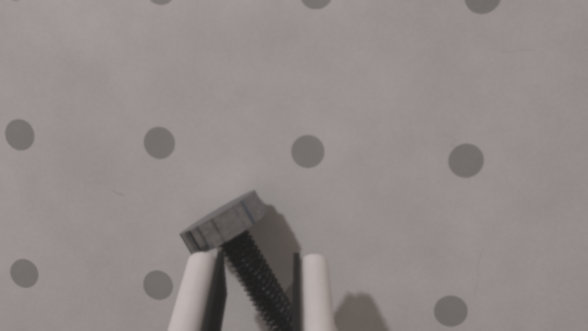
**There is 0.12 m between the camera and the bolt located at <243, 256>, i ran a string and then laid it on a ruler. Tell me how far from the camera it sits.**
0.12 m.

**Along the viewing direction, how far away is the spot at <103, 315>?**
0.145 m.

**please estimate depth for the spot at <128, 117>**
0.135 m.

